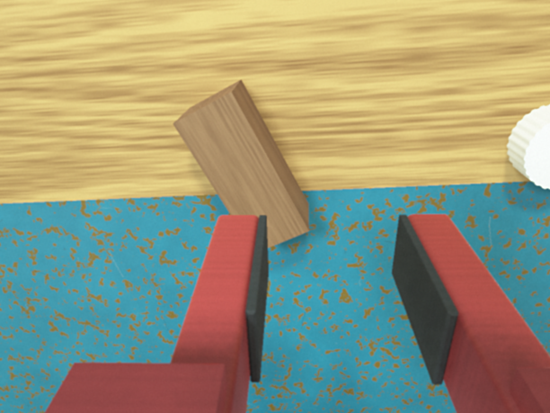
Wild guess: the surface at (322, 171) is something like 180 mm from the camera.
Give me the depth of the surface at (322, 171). Around 244 mm.
